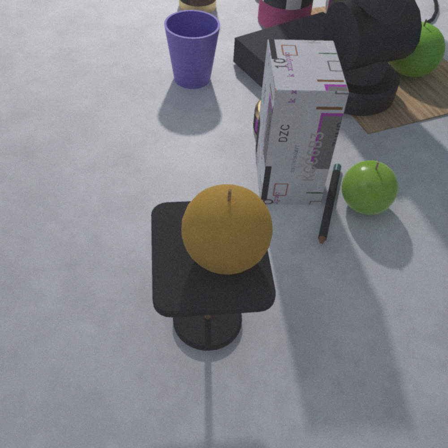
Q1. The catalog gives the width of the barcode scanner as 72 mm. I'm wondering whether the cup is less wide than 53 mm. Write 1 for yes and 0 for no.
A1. 0

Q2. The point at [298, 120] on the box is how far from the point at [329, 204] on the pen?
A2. 126 mm

